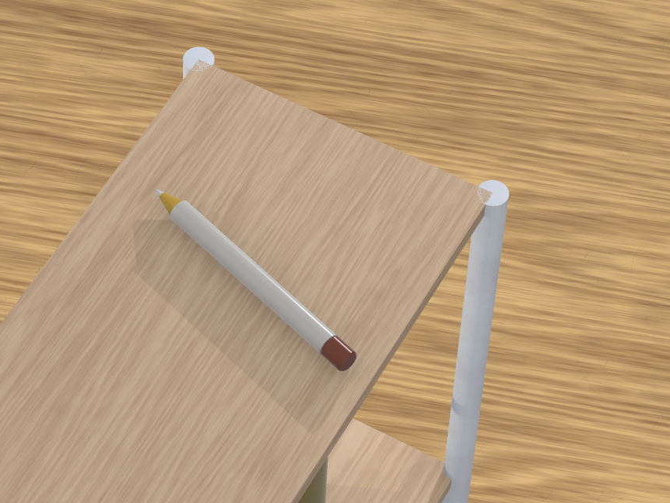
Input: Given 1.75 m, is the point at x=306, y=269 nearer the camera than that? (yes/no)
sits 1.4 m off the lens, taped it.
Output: yes
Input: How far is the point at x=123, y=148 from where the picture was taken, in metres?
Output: 2.92
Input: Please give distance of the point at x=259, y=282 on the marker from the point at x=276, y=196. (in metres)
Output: 0.06
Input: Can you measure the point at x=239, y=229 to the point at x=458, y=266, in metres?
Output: 1.44
